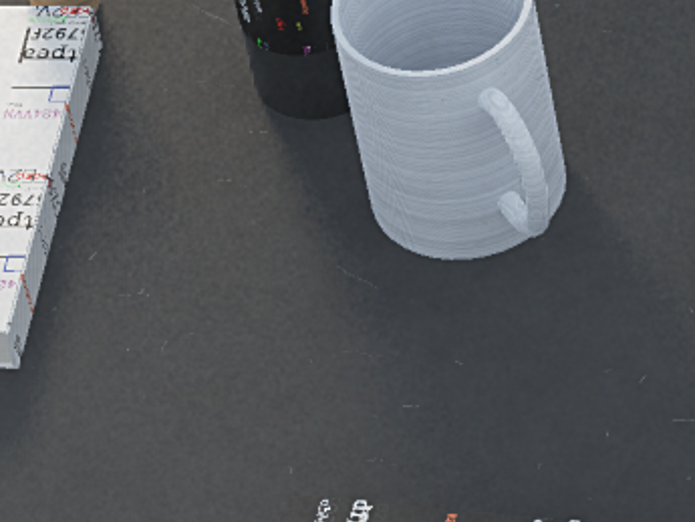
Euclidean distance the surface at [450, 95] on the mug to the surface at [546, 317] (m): 0.1
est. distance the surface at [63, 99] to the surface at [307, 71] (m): 0.1
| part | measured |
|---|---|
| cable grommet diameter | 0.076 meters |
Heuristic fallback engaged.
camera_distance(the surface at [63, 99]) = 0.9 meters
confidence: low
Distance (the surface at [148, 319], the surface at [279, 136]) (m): 0.1
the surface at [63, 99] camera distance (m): 2.5
